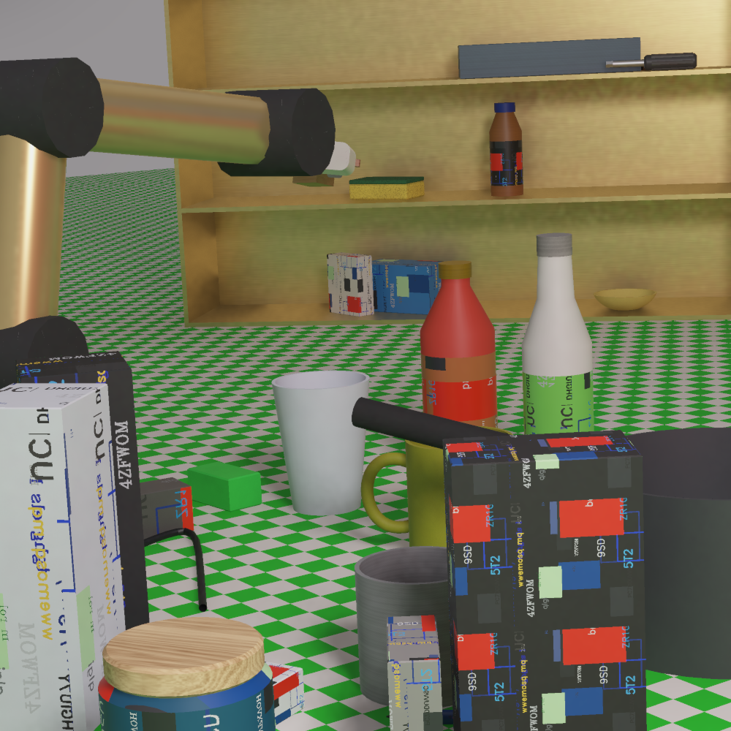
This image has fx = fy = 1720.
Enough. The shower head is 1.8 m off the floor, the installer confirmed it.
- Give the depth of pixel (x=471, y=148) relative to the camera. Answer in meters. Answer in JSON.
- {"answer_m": 2.584}
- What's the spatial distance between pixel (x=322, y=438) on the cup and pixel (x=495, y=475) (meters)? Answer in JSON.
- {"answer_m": 0.575}
